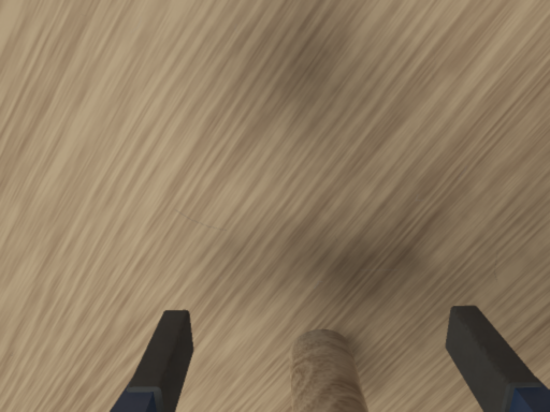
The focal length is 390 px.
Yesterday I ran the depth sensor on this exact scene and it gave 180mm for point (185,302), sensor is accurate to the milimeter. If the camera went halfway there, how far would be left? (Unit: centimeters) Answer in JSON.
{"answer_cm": 9}
